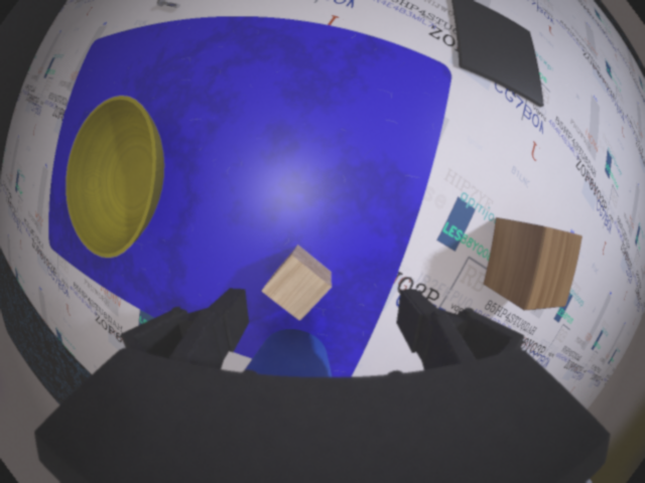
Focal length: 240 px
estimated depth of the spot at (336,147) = 6.1 in
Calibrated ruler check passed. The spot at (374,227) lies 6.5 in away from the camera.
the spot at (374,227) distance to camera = 6.5 in
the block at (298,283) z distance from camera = 5.6 in
